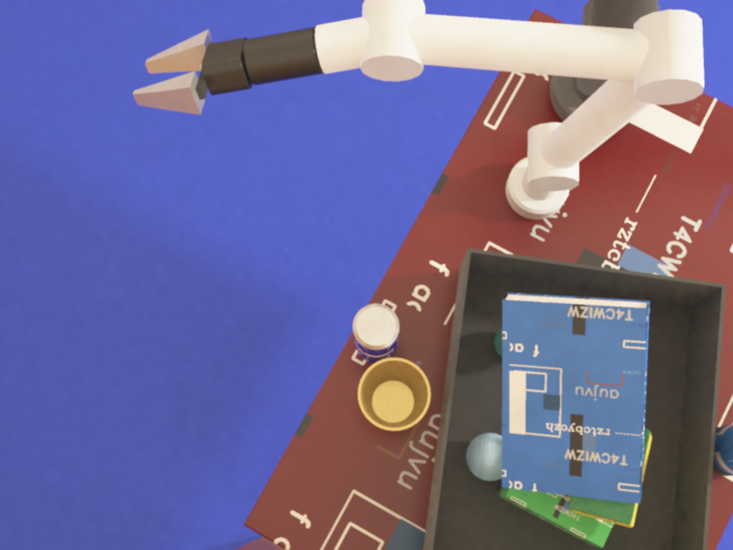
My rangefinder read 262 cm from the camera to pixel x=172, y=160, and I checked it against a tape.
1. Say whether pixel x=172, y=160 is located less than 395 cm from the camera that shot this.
Yes.
